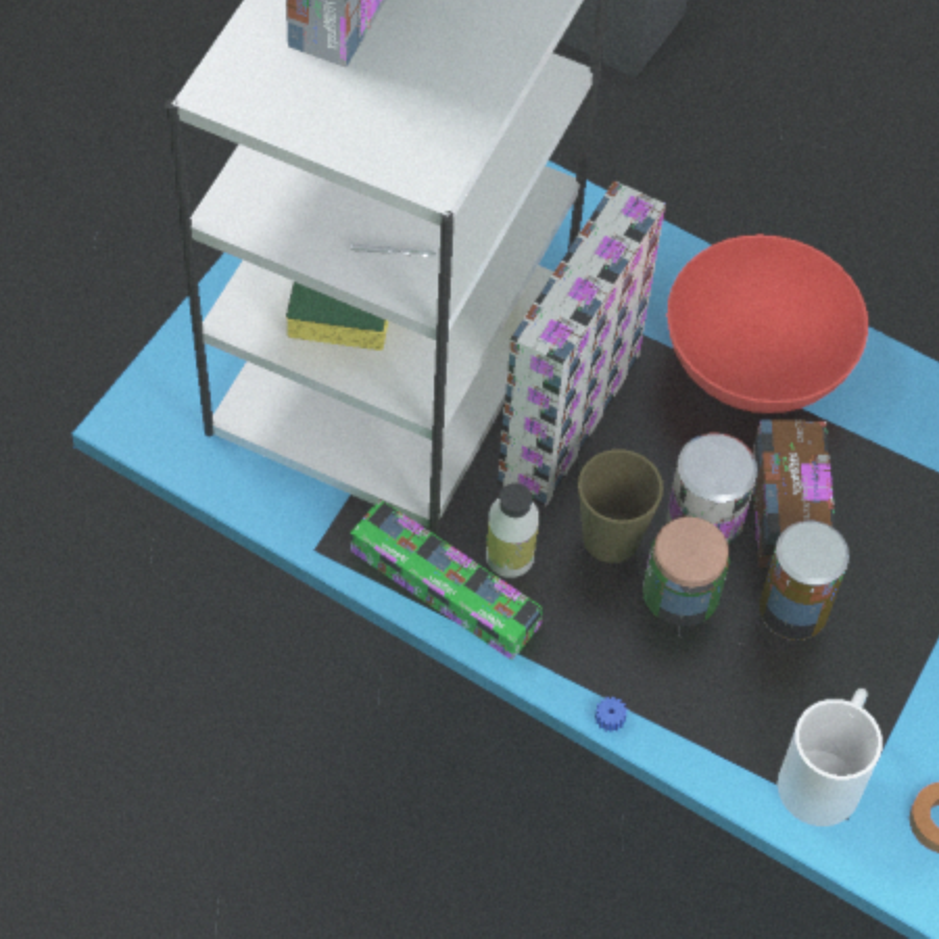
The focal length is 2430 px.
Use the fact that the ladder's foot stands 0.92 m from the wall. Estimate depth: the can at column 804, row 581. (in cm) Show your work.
Physical size ≈ 6.2 cm
Endpoints: (770, 569), (836, 591)
Apparent size = √((836 - 770)² + (591 - 569)²) = 70 px
Distance = focal length · physical size / apparent size = 2430 · 6.2 / 70 = 215.2 cm
